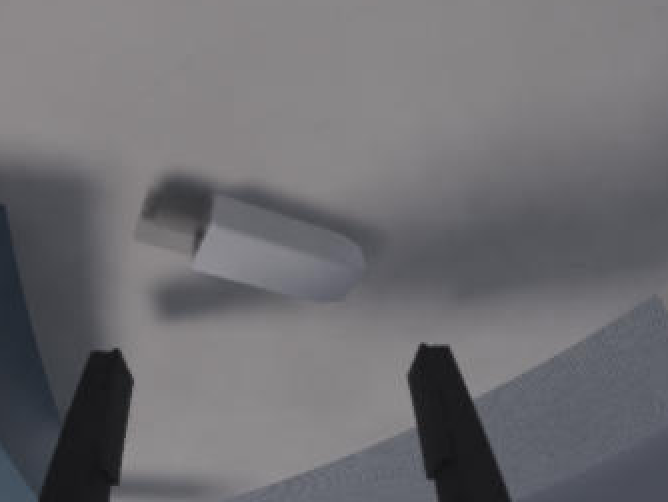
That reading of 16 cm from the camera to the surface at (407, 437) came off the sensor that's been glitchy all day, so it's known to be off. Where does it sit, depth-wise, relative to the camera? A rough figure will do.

213 cm.

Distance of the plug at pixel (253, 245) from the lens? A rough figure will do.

11 cm.

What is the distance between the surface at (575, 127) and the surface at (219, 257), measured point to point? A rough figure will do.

9 cm.

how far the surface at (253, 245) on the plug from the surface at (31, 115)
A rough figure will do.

6 cm.

